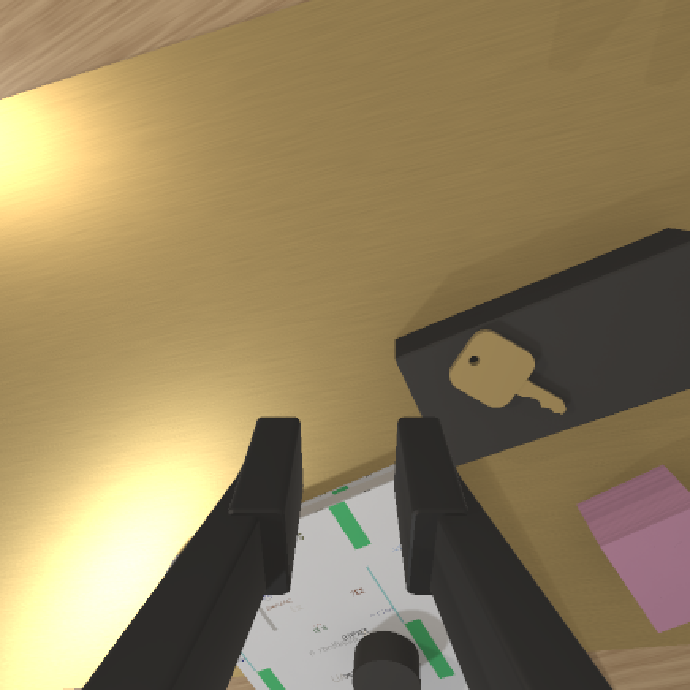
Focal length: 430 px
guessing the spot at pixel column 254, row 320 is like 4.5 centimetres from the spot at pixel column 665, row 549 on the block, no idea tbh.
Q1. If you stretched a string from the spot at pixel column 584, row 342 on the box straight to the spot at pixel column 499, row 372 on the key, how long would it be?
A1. Estimated: 3.2 centimetres.

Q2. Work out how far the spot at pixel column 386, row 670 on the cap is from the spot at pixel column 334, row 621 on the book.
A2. approx 3.2 centimetres

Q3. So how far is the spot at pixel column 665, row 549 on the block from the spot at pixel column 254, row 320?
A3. About 19.4 centimetres apart.

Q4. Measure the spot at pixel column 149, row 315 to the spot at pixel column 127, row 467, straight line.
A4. Approximately 8.4 centimetres.

